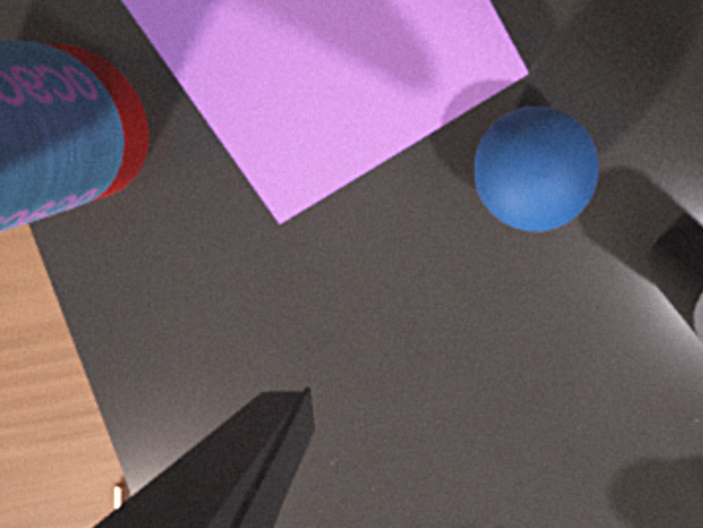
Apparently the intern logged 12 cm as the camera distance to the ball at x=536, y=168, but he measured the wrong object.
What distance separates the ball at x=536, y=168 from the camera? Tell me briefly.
The scene depth at the ball at x=536, y=168 is 15.4 cm.
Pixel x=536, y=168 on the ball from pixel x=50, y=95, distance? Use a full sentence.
Between pixel x=536, y=168 on the ball and pixel x=50, y=95, the distance is 13.7 cm.
